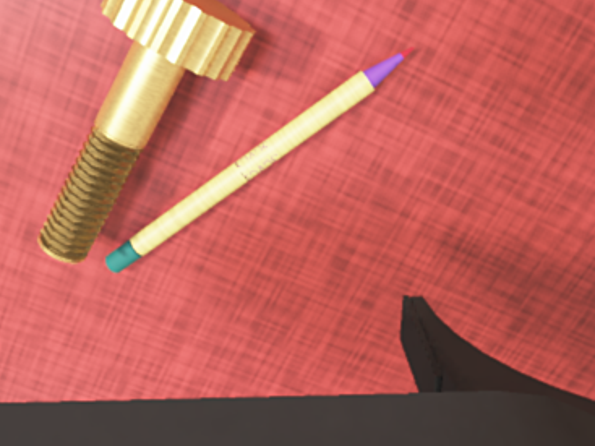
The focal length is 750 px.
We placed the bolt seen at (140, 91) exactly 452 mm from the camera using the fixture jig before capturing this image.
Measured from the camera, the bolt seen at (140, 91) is 452 mm away.
